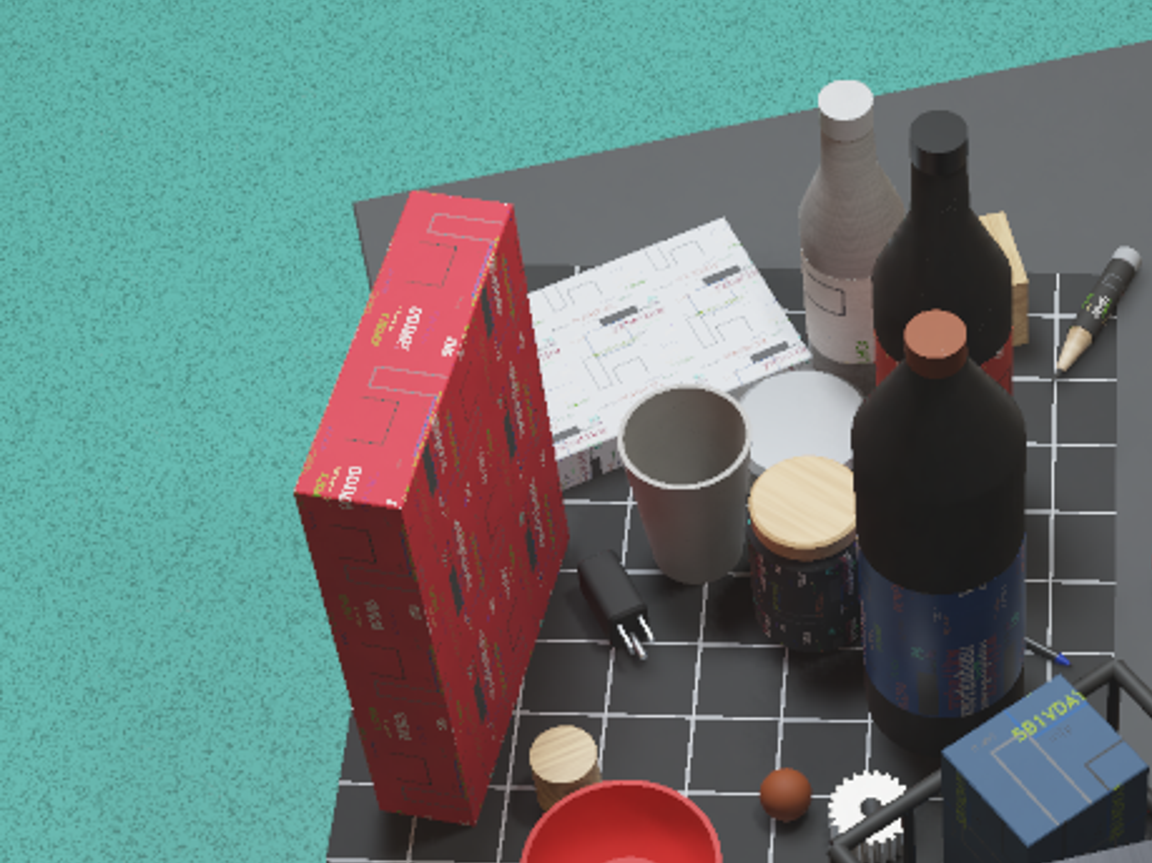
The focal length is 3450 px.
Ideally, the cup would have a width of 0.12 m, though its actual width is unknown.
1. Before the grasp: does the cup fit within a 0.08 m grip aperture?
yes
